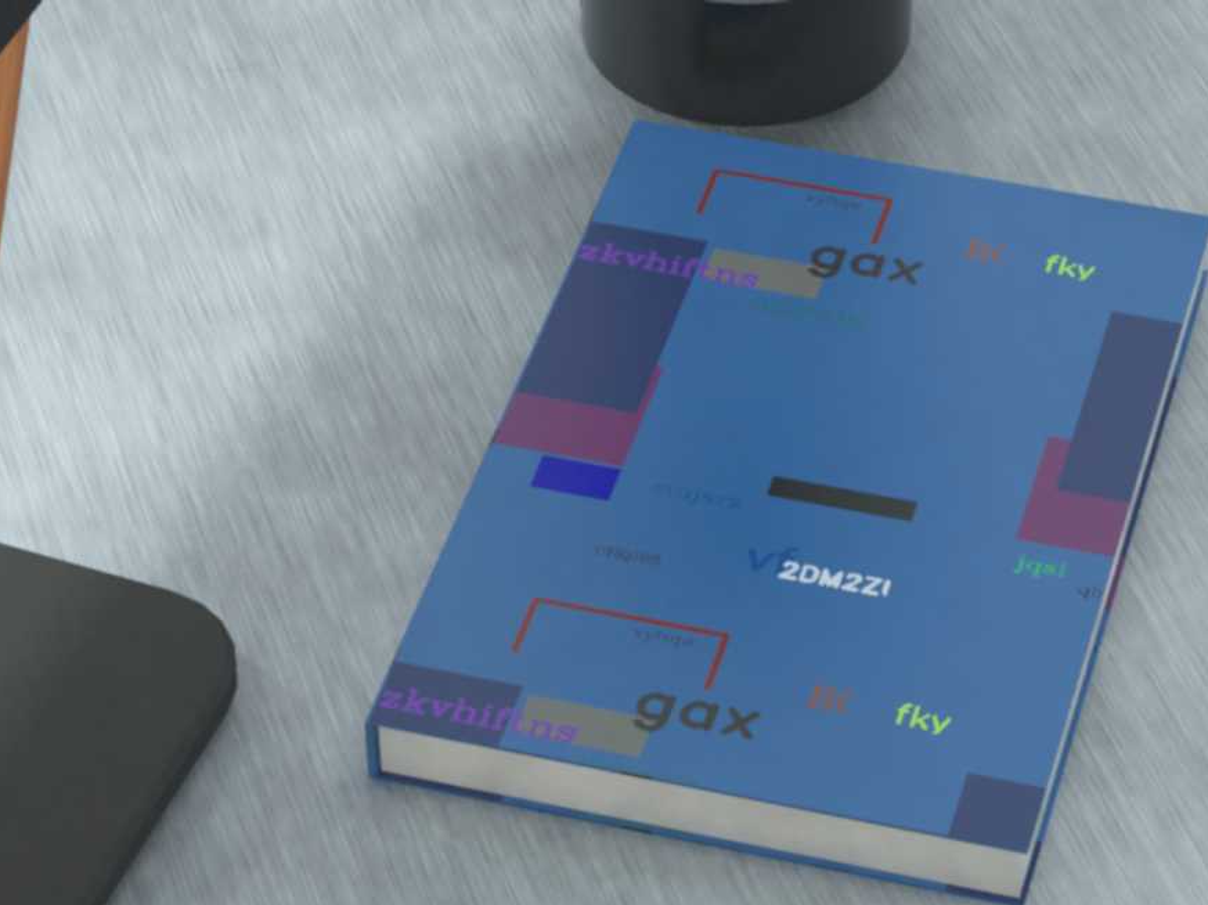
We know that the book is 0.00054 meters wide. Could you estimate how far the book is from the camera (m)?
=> about 1.053 meters
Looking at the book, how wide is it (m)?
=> 0.00054 meters can't be right. It looks like about 0.151 meters.
